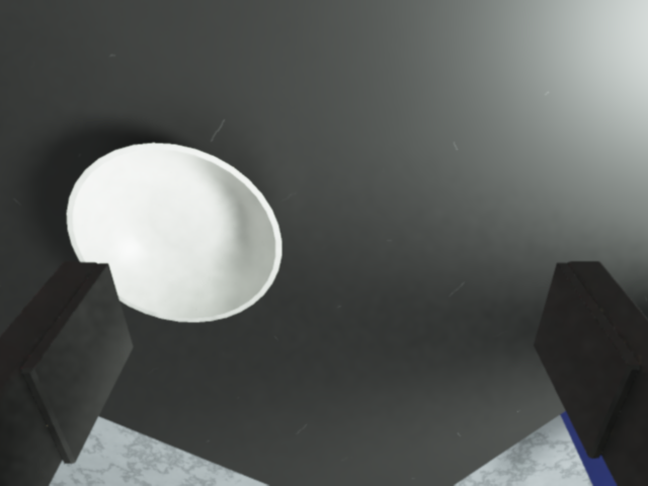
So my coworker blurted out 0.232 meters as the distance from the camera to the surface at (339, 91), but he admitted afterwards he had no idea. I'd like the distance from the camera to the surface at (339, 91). 0.268 meters
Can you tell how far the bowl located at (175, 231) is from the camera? 0.314 meters
